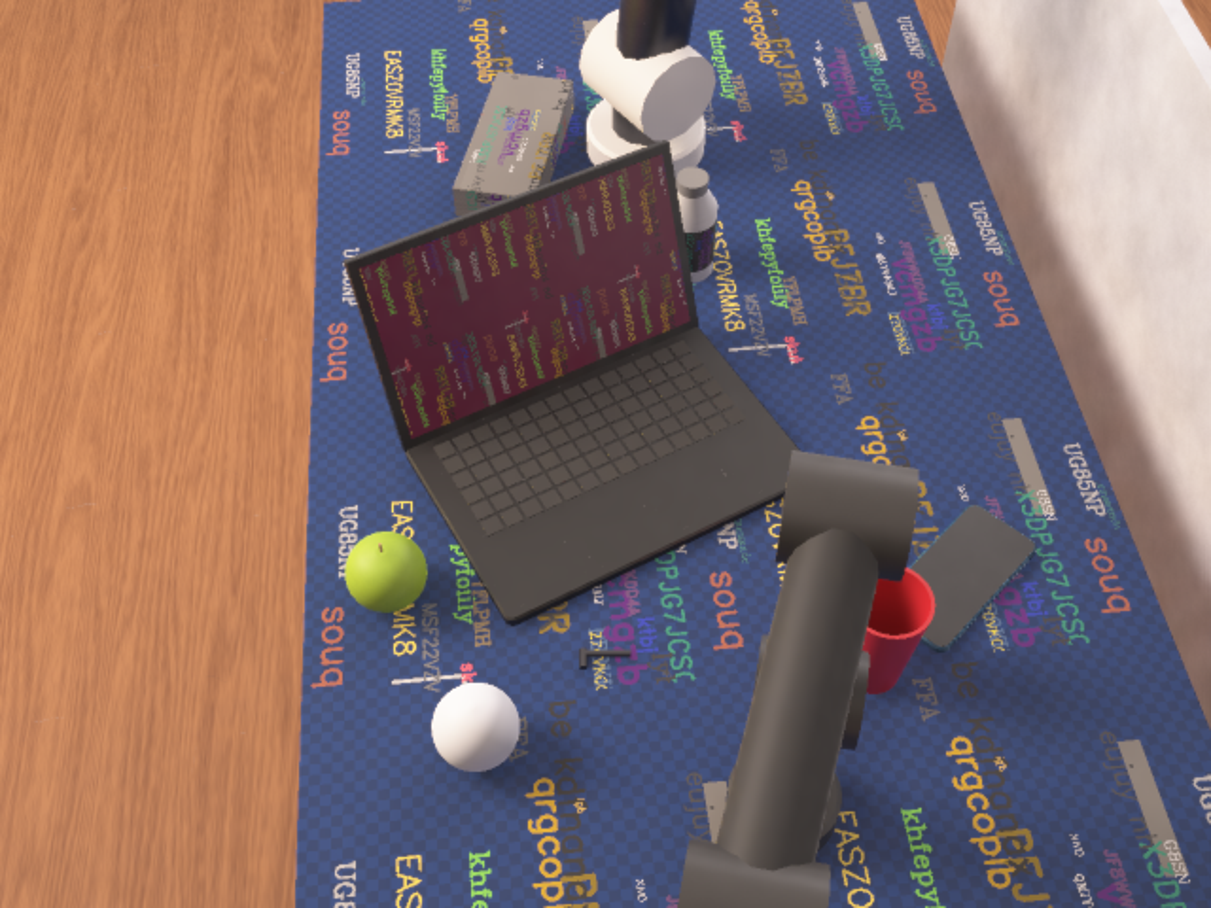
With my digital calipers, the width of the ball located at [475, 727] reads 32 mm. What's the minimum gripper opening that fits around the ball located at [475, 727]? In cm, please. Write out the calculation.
Physical span: about 3.2 cm (as stated)
Answer: 3.2 cm
